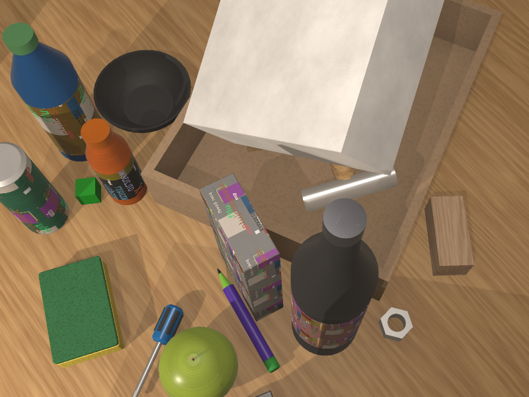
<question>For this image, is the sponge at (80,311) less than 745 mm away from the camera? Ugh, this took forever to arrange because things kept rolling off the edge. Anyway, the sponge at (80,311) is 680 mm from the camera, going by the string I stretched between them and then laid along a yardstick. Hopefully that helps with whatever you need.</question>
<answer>yep</answer>
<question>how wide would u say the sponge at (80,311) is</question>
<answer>around 77 mm</answer>
